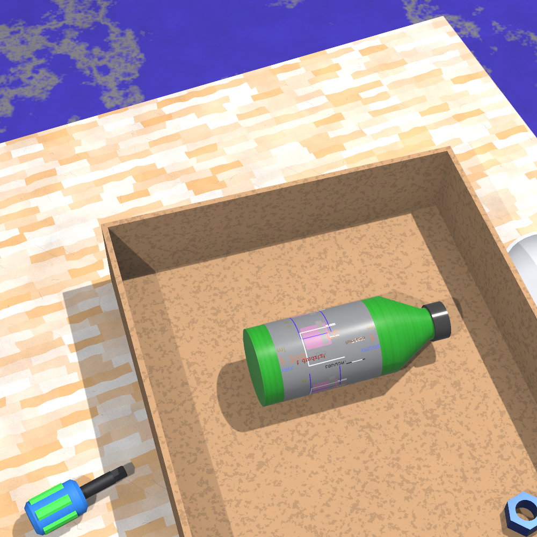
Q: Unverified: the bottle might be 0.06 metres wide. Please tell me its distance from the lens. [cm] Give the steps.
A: Real span ~ 6.0 cm
Edge pixels: (339, 305), (358, 381)
Span in the image = sqrt((358 - 339)**2 + (381 - 305)**2) = 78 px
Focal length ~ 1090 px
Distance = focal length * real span / span in the image = 1090 * 6.0 / 78 = 83.8 cm
